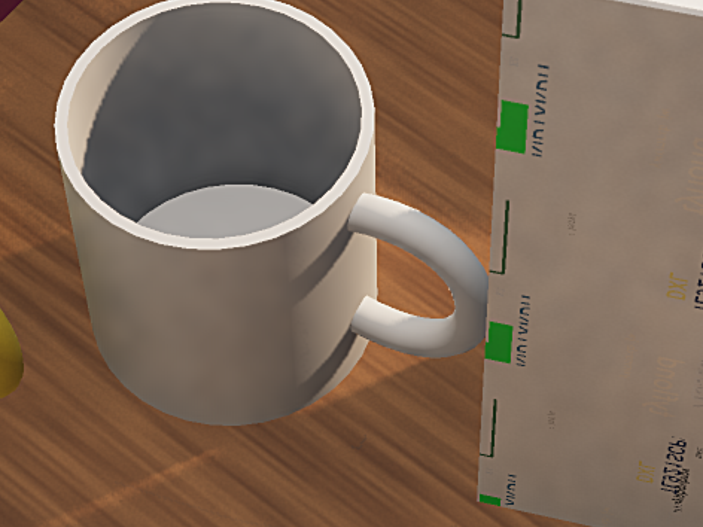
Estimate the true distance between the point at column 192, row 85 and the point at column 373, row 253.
6.5 centimetres.
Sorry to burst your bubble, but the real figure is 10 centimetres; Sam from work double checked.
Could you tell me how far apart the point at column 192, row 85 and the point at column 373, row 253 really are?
10 centimetres.
